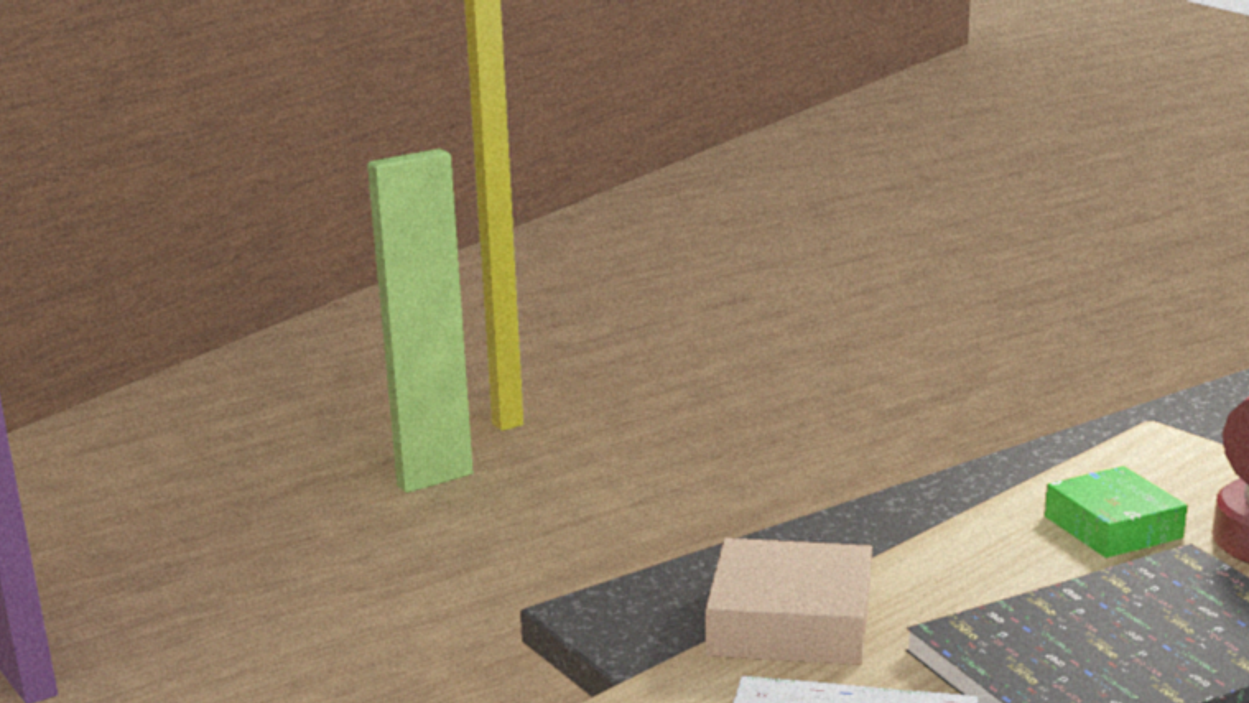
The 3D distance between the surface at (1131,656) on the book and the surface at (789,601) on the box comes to 0.22 meters.
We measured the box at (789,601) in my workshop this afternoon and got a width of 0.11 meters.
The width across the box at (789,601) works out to 0.11 meters.
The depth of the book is 1.32 meters.
